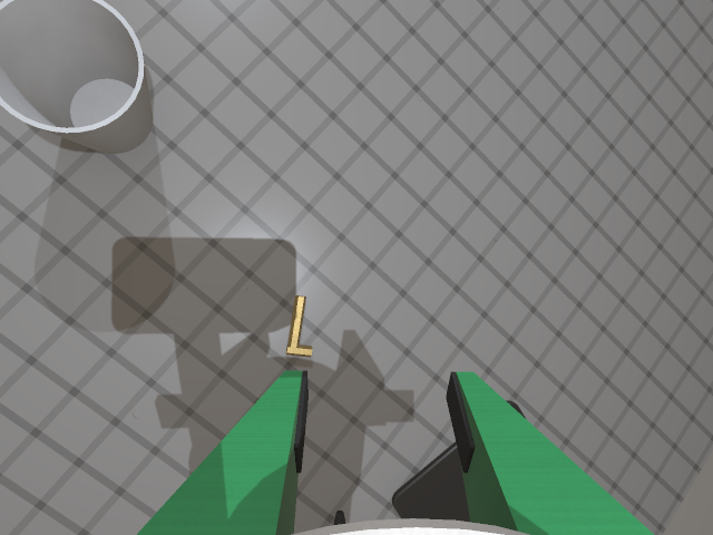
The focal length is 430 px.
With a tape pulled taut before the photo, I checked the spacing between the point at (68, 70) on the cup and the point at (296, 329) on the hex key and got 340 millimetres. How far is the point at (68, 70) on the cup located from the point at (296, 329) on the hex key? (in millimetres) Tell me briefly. 340 millimetres
